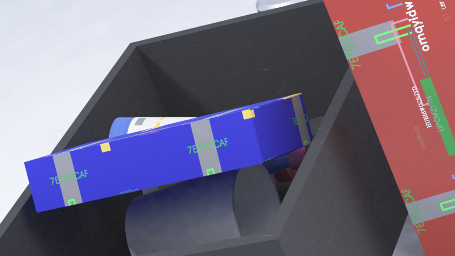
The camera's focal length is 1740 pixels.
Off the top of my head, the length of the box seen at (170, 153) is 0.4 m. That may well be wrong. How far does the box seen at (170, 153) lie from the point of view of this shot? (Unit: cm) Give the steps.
Physical size ≈ 21.1 cm
Edge pixels: (30, 187), (308, 121)
Size in pixels = √((308 - 30)² + (187 - 121)²) = 286 px
Distance = focal length × physical size / size in pixels = 1740 × 21.1 / 286 = 128.4 cm
